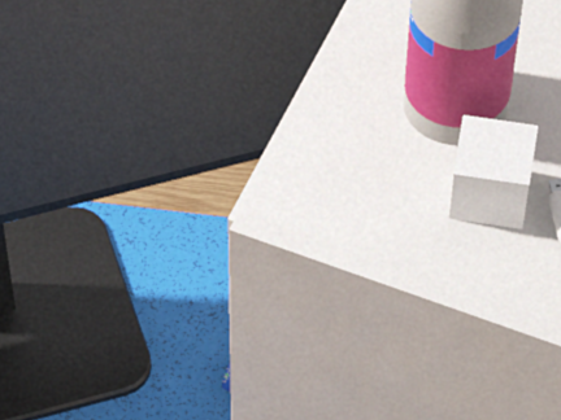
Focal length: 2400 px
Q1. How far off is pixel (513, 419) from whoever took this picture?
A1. around 1.238 m

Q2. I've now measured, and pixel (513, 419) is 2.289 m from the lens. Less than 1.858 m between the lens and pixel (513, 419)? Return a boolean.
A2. false

